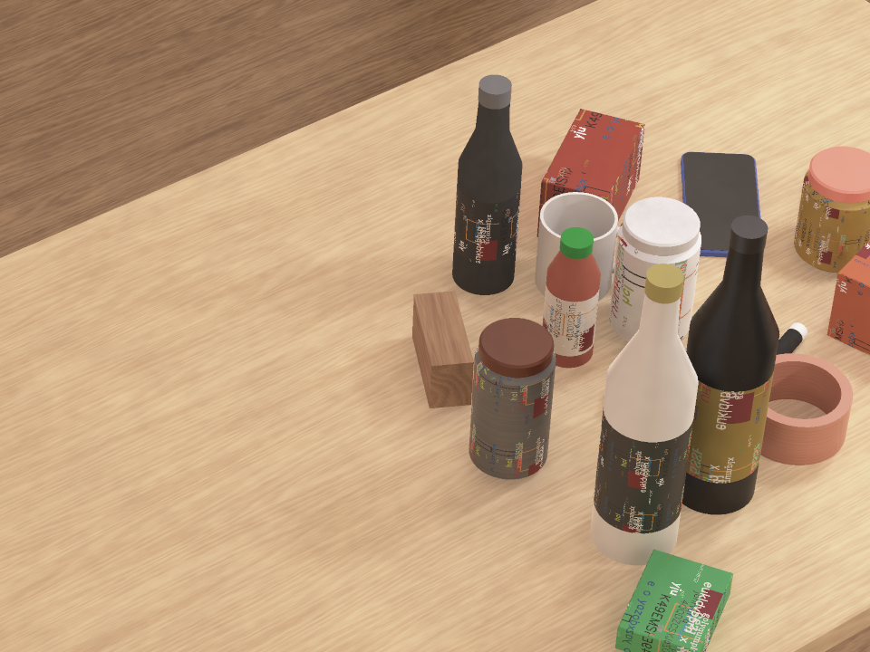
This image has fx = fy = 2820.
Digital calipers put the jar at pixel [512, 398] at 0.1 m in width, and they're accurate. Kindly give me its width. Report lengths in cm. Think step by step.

Physical size ≈ 10.0 cm (as stated)
There's nothing to calculate: the width is 10.0 cm.
